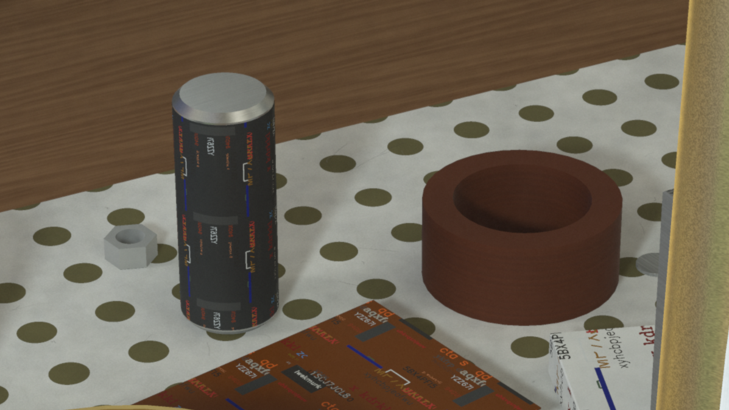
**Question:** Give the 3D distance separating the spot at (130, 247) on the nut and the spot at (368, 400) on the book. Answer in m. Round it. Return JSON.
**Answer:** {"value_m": 0.2}

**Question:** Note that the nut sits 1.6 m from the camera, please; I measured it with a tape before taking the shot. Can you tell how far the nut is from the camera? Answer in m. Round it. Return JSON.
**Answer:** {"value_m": 1.6}

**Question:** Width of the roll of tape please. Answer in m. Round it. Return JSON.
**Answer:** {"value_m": 0.1}

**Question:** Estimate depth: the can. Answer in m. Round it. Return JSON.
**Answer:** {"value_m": 1.5}

